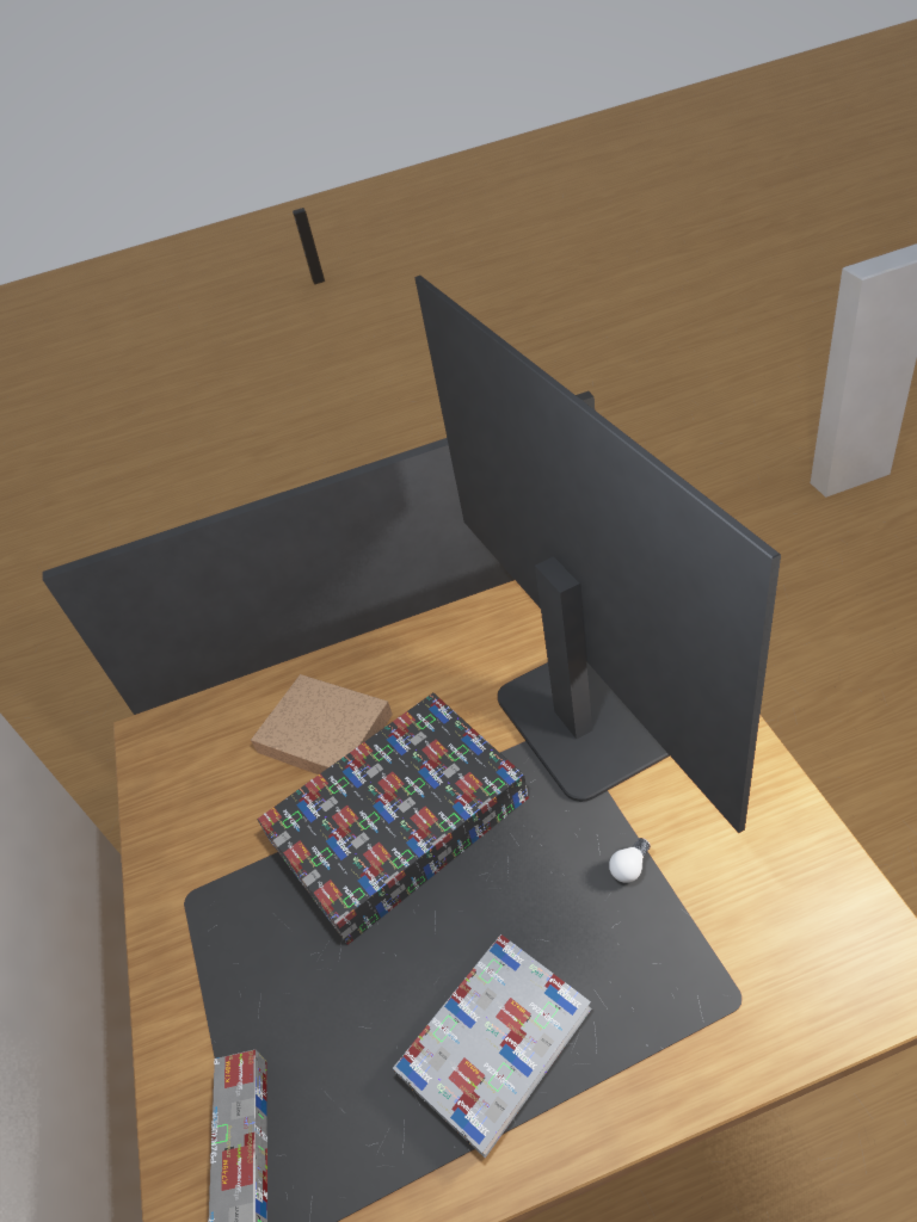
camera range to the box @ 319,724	1219 mm
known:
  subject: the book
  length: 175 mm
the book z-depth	899 mm
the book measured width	122 mm
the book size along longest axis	175 mm
